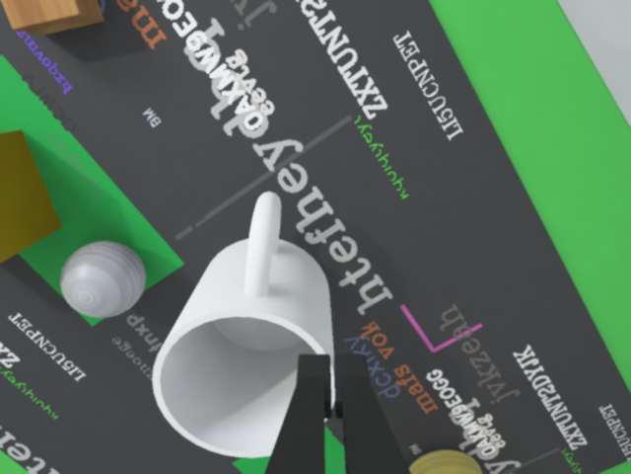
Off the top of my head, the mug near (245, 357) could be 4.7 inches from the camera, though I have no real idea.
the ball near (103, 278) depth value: 7.8 inches.
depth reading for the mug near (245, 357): 9.5 inches.
